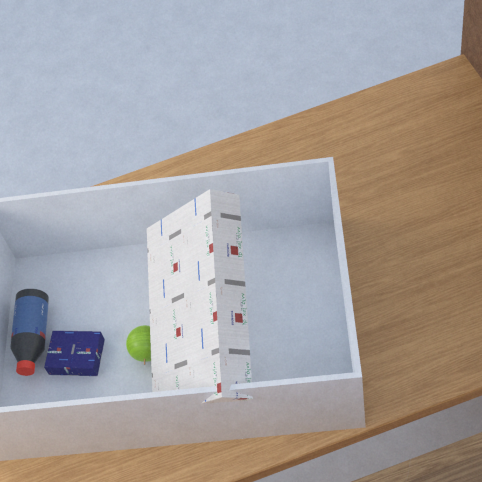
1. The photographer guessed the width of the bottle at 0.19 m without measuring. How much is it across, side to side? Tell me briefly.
Width-wise, the bottle comes in at 0.06 m.
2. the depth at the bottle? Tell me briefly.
The range from the camera to the bottle is 1.6 m.
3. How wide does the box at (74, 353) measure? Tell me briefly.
Edge to edge, the box at (74, 353) spans 0.09 m.
